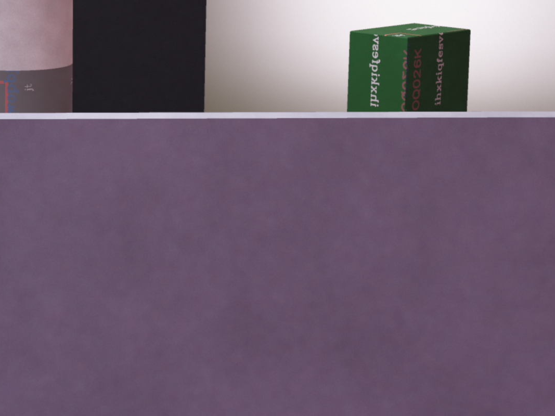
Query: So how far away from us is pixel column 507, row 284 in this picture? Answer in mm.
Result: Roughly 1127 mm.
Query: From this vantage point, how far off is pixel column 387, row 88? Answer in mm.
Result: Roughly 1621 mm.
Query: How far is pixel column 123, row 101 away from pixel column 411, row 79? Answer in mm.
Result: Roughly 1522 mm.
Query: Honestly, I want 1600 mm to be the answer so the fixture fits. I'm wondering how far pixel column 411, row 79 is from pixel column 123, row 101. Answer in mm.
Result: Roughly 1522 mm.
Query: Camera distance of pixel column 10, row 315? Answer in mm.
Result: Roughly 1076 mm.
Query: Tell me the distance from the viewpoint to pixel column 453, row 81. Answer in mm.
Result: Roughly 1663 mm.
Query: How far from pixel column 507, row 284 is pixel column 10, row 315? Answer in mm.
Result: Roughly 280 mm.
